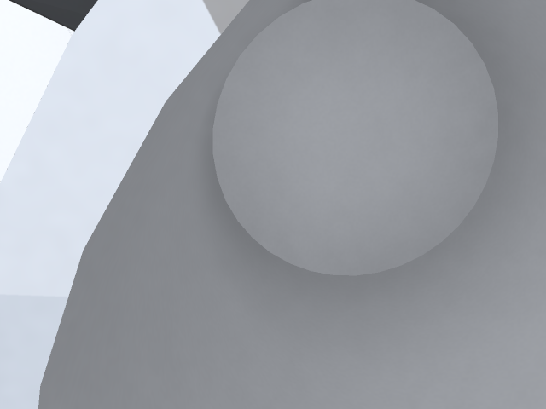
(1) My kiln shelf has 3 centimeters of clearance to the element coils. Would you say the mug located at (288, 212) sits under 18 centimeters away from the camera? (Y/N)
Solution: Y.
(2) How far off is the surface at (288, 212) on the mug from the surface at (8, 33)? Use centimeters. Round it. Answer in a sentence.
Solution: A straight line from the surface at (288, 212) on the mug to the surface at (8, 33) would be 7 centimeters long.
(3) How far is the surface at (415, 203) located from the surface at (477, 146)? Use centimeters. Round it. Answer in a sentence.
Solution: In the real scene, the surface at (415, 203) and the surface at (477, 146) are separated by 2 centimeters, point to point.
